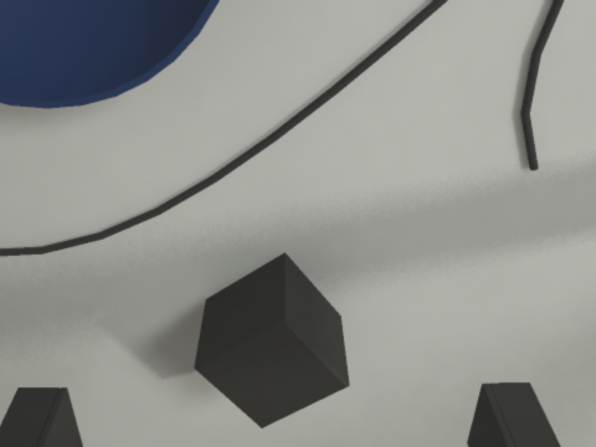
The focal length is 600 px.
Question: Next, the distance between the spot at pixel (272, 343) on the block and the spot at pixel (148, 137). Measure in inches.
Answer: Measured in 3D, the distance from the spot at pixel (272, 343) on the block to the spot at pixel (148, 137) is 4.5 inches.

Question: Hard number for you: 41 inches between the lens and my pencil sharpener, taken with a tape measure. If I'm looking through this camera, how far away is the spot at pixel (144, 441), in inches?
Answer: The spot at pixel (144, 441) is at a depth of 15.8 inches.

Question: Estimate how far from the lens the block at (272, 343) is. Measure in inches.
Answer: Relative to the camera, the block at (272, 343) sits at a depth of 11.1 inches.

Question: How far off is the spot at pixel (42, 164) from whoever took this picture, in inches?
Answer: The camera is separated from the spot at pixel (42, 164) by 11.4 inches.

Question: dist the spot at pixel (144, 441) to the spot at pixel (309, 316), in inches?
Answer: The vector from the spot at pixel (144, 441) to the spot at pixel (309, 316) has a length of 7.1 inches.

